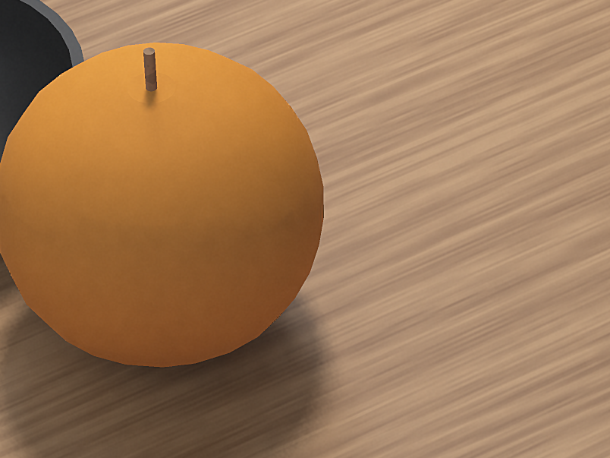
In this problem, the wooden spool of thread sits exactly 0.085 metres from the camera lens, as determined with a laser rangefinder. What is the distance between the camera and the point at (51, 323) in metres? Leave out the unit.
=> 0.703
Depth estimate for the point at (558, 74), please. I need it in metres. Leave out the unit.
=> 0.799
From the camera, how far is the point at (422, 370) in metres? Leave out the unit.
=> 0.722
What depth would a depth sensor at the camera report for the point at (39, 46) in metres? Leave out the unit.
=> 0.778
